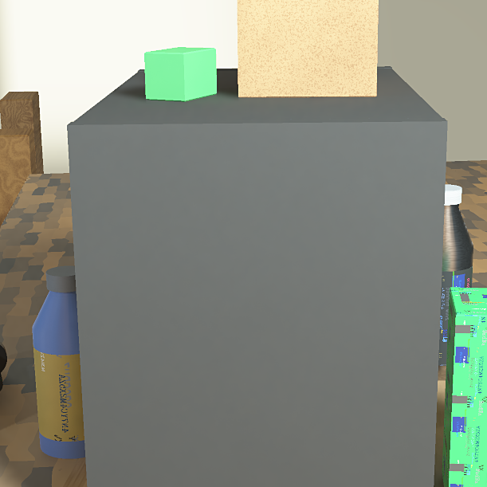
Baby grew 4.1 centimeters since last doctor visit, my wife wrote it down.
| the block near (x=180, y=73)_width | 3.7 centimeters |
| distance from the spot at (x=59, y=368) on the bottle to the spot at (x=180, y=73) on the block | 25.6 centimeters |
